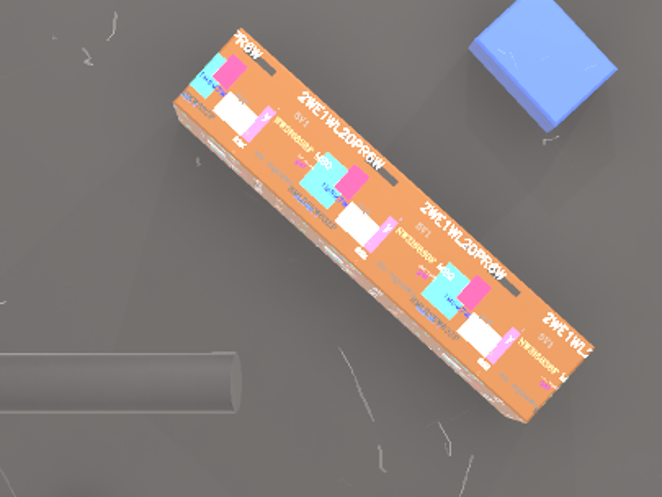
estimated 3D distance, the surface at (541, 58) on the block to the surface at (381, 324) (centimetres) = 12.2
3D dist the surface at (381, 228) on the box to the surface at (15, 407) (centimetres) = 15.3
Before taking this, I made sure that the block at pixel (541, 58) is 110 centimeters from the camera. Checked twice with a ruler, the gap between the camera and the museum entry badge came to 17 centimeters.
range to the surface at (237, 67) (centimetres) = 103.9
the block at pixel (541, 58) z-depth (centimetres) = 110
